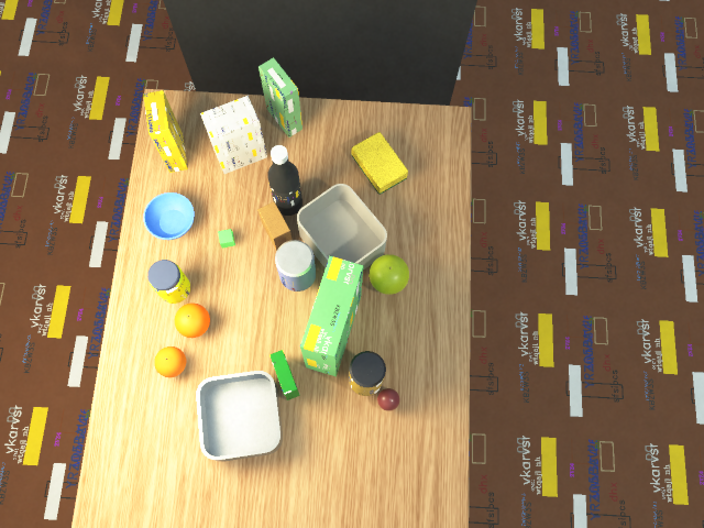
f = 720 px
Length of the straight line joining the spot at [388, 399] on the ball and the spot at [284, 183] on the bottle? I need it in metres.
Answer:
0.45 metres
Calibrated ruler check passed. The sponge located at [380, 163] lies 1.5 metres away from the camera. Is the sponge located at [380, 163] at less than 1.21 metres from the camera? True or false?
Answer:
false
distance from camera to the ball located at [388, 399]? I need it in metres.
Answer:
1.34 metres
